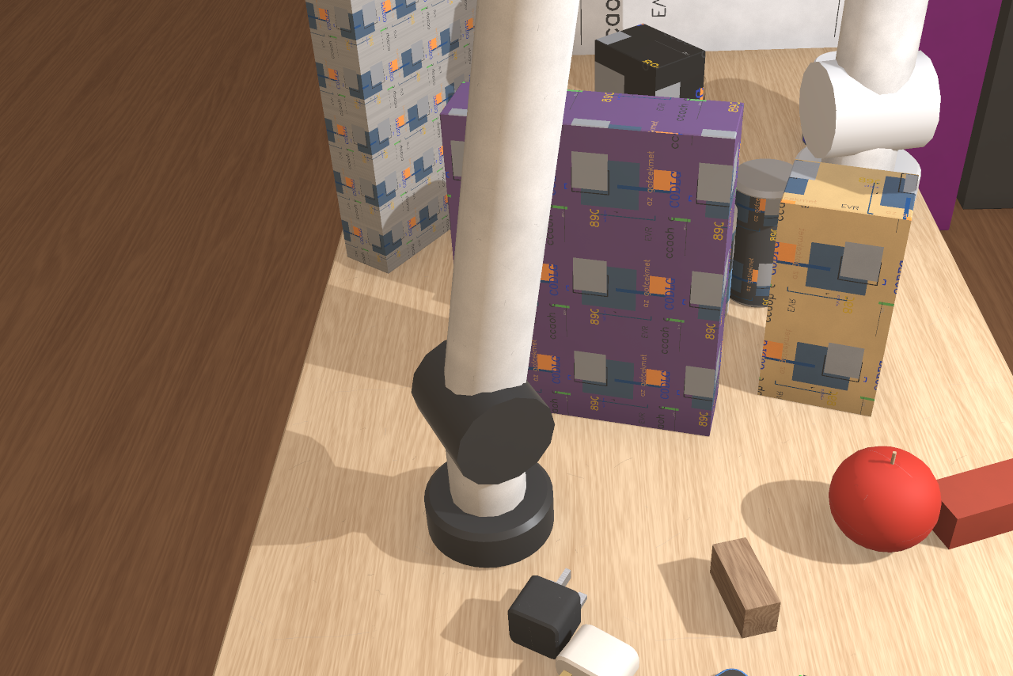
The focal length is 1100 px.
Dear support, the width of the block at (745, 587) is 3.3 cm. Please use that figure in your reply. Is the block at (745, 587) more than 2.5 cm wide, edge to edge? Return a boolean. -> True
